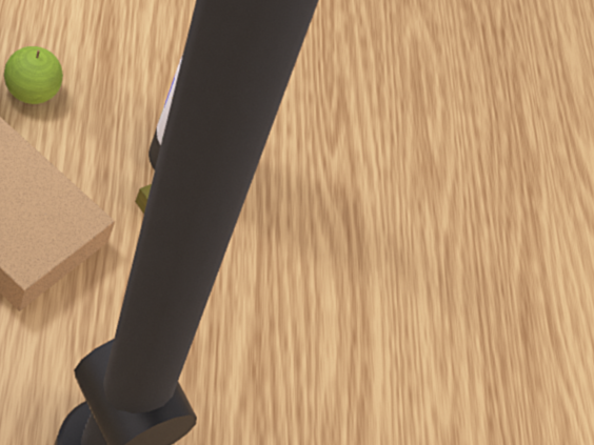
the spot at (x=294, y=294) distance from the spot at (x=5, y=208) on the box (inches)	12
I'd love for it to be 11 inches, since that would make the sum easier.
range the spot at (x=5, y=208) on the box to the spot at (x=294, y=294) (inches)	12
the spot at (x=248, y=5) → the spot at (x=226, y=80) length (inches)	2
